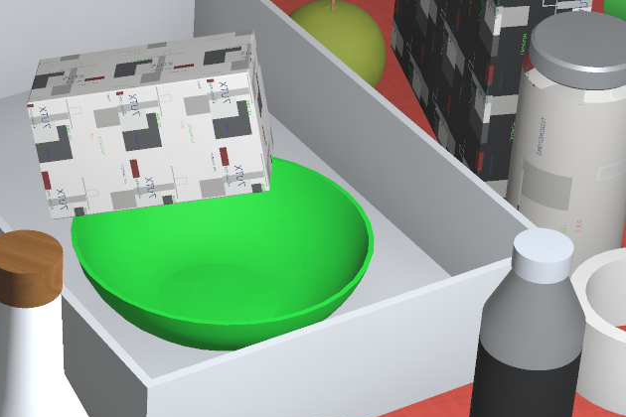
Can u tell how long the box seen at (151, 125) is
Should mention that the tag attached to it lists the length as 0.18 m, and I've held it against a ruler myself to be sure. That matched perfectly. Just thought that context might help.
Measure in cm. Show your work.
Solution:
True size ≈ 18.0 cm (your figure)
So the length is 18.0 cm.
